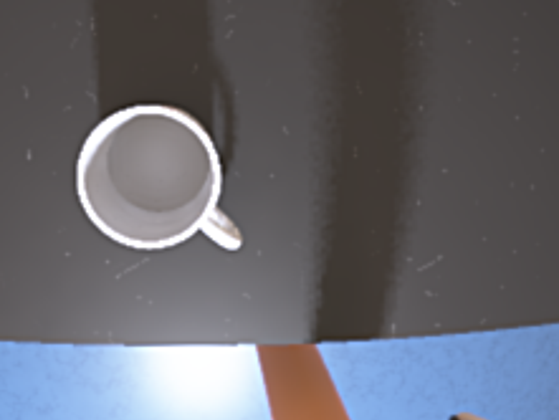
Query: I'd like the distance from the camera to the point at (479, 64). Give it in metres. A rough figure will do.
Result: 0.38 m
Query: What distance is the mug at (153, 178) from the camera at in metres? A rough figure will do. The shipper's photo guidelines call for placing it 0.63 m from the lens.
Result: 0.35 m
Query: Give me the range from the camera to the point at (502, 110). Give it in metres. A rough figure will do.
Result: 0.39 m
